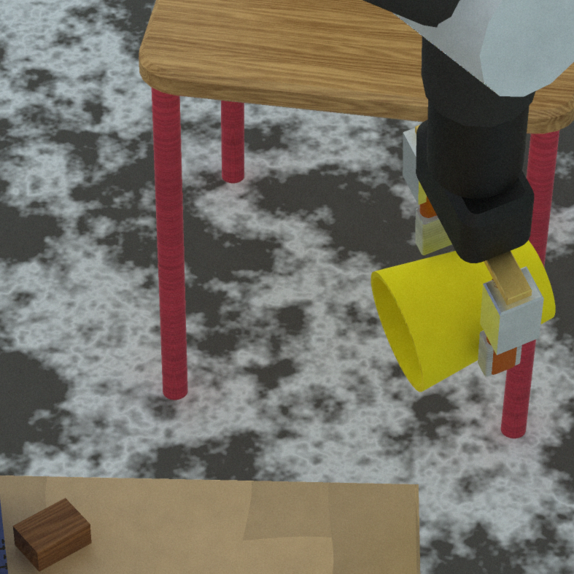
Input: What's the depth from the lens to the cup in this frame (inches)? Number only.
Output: 45.8
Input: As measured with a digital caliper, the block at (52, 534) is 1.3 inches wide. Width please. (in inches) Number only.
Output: 1.3
